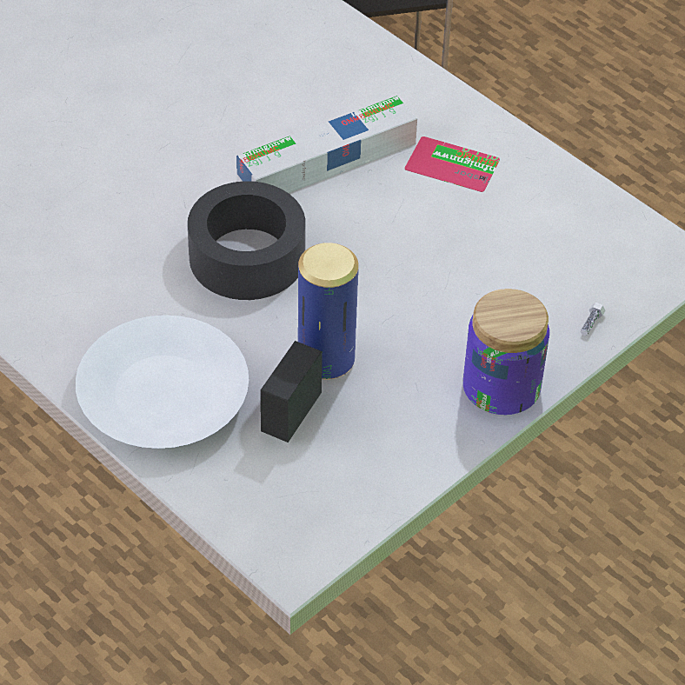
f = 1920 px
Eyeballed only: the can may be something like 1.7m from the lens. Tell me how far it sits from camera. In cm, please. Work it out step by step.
Real size ≈ 5.2 cm
Endpoints: (298, 310), (356, 310)
Apparent size = 356 - 298 = 58 px
Distance = focal length · real size / apparent size = 1920 · 5.2 / 58 = 172.1 cm
